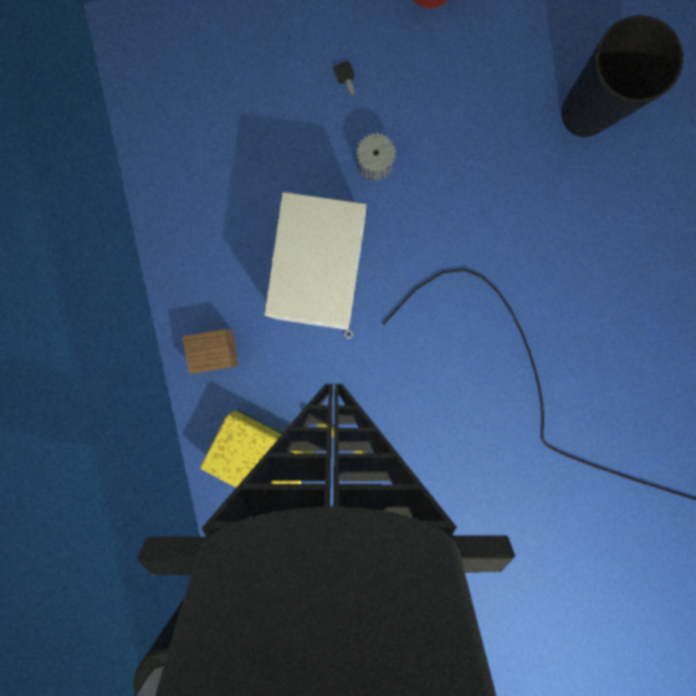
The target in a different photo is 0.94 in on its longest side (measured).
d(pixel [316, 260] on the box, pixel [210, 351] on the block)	6.5 in
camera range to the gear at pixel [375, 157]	15.1 in
